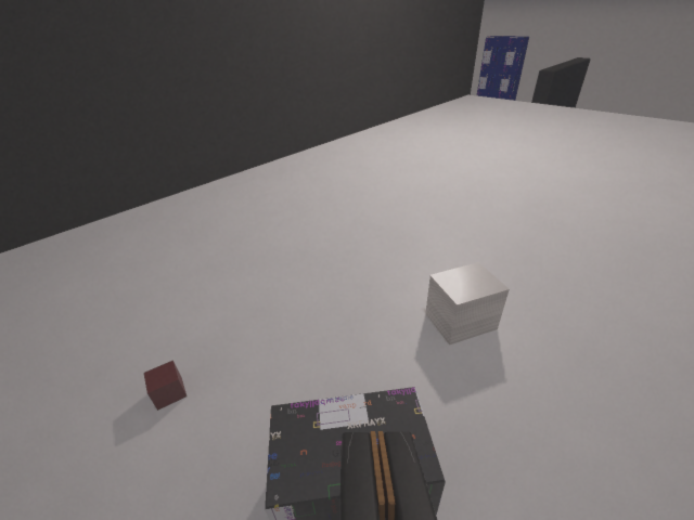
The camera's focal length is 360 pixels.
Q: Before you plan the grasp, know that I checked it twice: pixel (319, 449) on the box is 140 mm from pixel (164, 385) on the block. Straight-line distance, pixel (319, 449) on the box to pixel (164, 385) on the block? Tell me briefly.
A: It comes to 140 mm.
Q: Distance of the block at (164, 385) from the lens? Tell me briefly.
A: It's 255 mm away.
